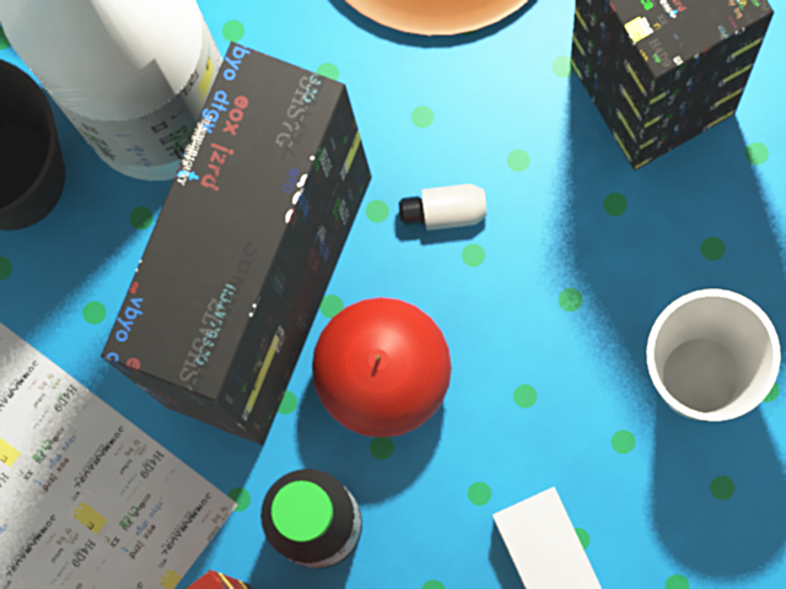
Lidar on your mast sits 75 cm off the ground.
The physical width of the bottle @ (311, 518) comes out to 5 cm.
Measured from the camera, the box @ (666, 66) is 121 cm away.
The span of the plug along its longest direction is 5 cm.
